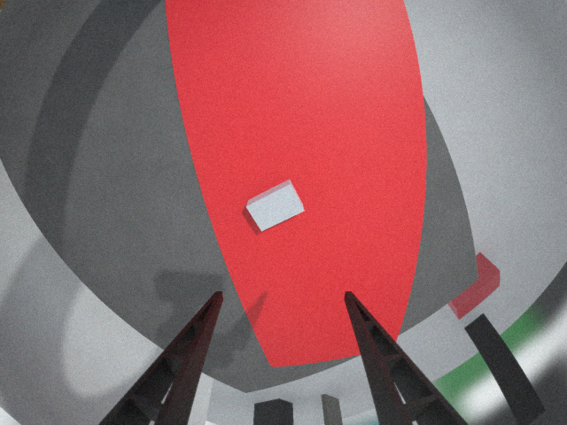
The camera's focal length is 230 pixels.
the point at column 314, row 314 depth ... 0.273 m
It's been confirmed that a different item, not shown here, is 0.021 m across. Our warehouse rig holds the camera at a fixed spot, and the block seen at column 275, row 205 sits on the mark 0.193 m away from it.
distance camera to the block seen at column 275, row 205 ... 0.193 m
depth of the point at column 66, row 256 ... 0.242 m
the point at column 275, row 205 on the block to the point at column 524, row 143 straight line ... 2.13 m
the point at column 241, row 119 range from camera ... 0.178 m
